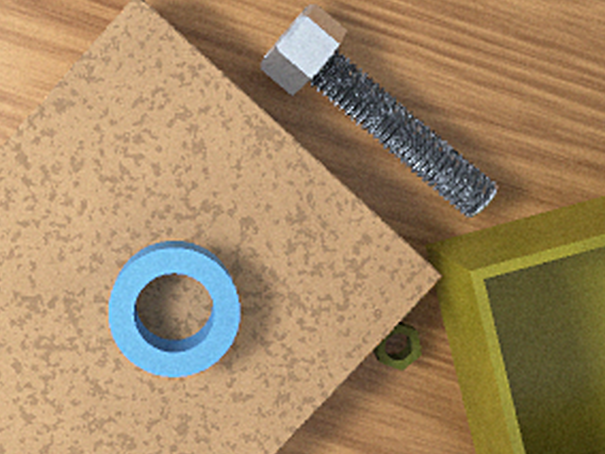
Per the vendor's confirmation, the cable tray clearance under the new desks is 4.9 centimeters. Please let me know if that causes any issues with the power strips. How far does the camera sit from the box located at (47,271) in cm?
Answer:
It's about 36.6 centimeters away.
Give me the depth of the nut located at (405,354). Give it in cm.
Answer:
Estimated at 42.2 centimeters.
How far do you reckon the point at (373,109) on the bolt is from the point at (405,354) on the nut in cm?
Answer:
Around 11.4 centimeters, point to point.
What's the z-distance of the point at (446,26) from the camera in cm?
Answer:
About 41.1 centimeters from the camera.
